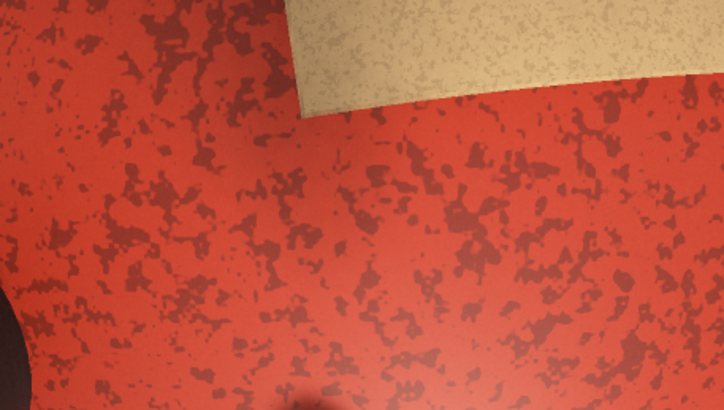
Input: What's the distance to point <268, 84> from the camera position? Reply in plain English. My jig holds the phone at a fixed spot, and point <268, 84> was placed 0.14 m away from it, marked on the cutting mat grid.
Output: The depth of point <268, 84> is 0.14 m.
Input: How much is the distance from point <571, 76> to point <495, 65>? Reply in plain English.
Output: As the crow flies, point <571, 76> to point <495, 65> is 0.013 m.
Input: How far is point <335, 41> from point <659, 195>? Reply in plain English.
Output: From point <335, 41> to point <659, 195> it is 0.096 m.
